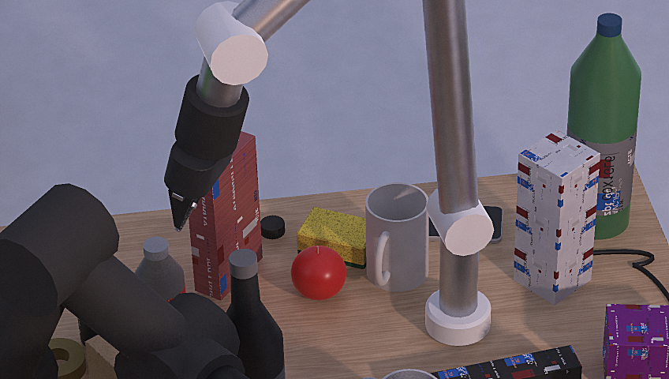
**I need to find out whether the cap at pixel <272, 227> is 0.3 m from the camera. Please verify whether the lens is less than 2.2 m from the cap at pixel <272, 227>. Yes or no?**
No

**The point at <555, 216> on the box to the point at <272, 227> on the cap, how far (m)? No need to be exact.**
0.4 m

